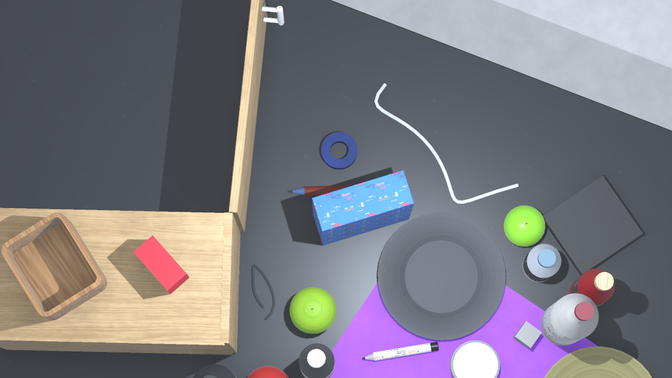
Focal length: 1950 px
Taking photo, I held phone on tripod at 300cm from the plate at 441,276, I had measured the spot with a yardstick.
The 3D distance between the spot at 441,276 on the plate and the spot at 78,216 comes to 58cm.
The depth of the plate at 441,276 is 300cm.
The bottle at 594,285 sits 282cm from the camera.
